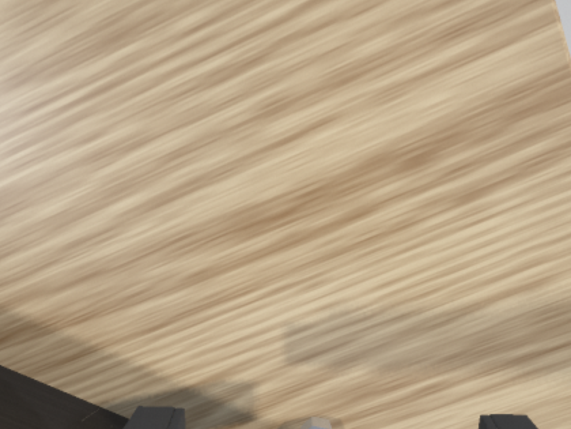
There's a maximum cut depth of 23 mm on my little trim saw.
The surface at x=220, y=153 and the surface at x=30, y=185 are 56 mm apart.
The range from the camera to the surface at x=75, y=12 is 137 mm.
